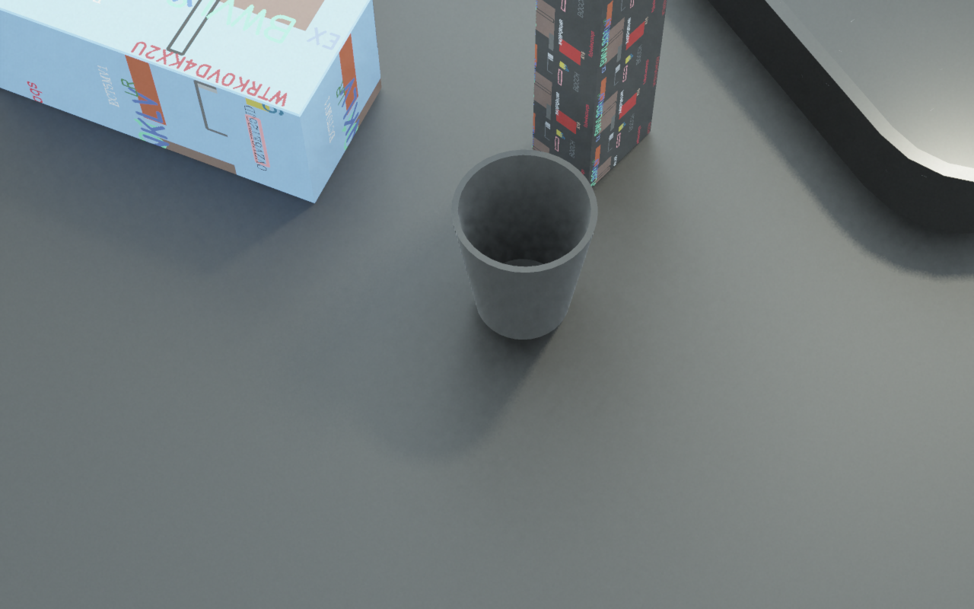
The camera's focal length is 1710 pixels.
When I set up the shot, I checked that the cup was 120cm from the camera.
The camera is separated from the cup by 120cm.
